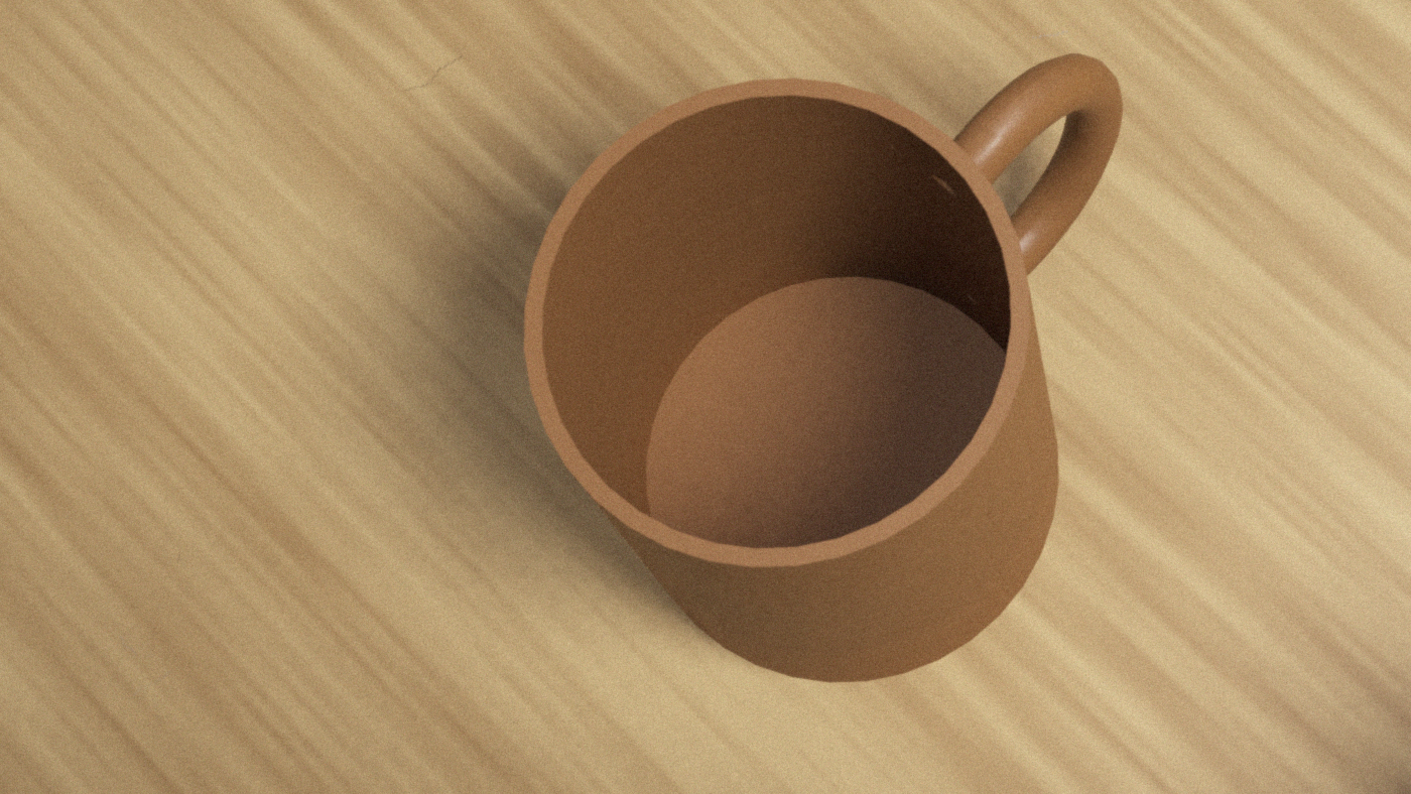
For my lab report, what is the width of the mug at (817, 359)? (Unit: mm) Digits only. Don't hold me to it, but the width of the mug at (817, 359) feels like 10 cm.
88
